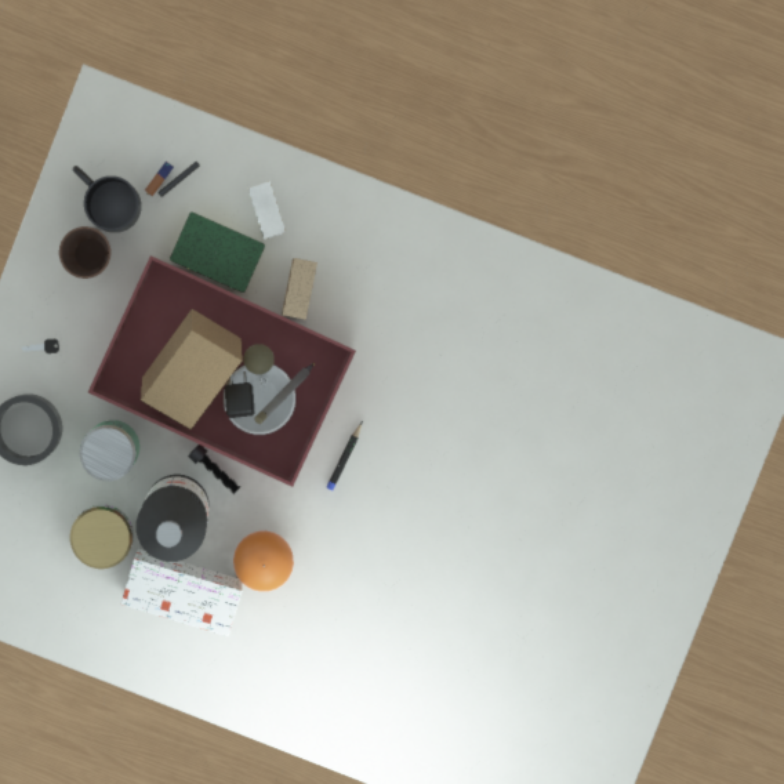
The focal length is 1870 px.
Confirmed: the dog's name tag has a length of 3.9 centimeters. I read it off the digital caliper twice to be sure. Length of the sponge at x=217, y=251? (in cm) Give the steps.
Distance from the camera ≈ 251.7 cm
Opposite edges: (179, 235), (255, 269)
Span in the image = √((255 - 179)² + (269 - 235)²) = 83 px
Physical span = distance from the camera · span in the image / focal length = 251.7 · 83 / 1870 = 11.2 cm
